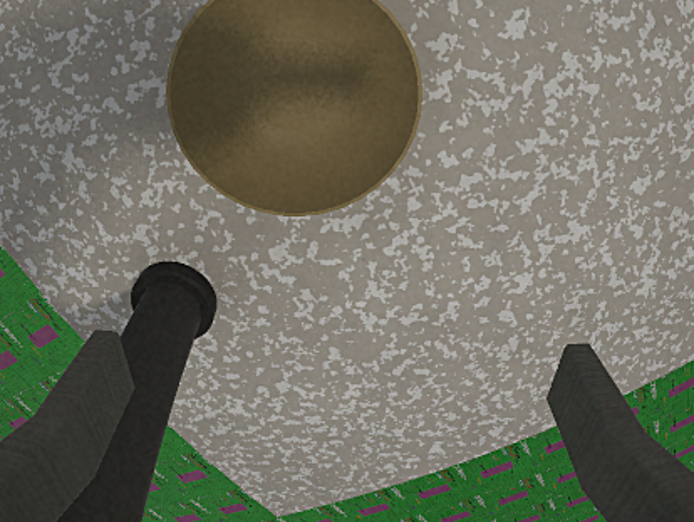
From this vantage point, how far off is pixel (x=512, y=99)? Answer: ~0.4 m.
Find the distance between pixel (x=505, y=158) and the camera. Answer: ~0.42 m.
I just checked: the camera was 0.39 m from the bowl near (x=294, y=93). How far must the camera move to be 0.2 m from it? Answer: 0.19 m.
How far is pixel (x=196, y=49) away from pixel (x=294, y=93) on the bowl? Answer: ~0.09 m.
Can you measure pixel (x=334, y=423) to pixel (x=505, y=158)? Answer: ~0.38 m.
